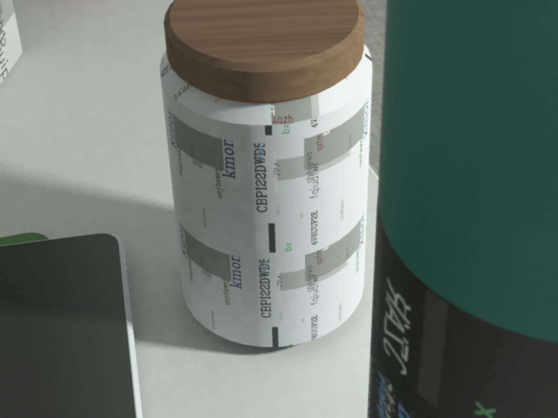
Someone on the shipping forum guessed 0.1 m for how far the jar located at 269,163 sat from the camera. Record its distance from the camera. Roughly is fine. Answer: Looks like 0.37 m.
